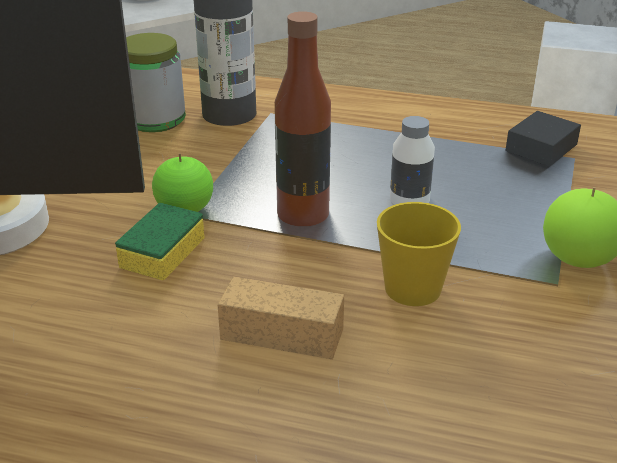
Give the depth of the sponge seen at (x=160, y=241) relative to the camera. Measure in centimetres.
About 86.6 cm
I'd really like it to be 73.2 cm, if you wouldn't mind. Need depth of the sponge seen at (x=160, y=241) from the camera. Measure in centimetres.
About 86.6 cm
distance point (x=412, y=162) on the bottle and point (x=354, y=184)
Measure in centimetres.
About 10.2 cm
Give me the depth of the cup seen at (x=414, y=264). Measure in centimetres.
About 79.3 cm
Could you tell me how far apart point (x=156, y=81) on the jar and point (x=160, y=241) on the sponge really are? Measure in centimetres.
About 30.7 cm
